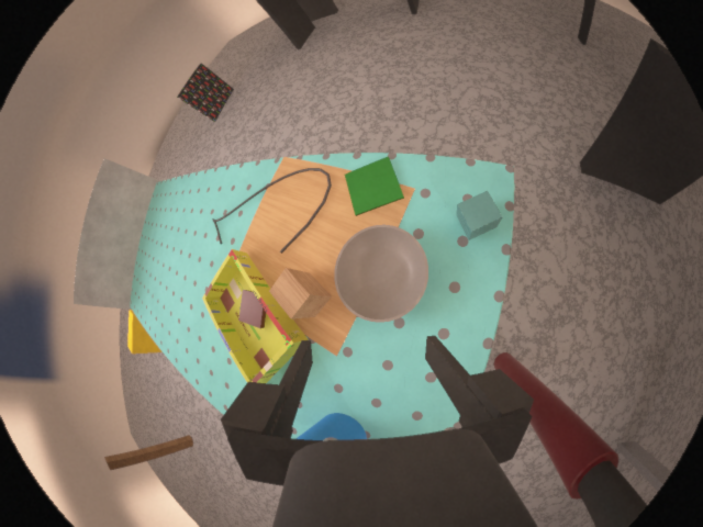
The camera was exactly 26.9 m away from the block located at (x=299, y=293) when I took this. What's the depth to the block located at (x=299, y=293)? I think there's been a mix-up: it looks like 26.9 centimetres, not 26.9 m.
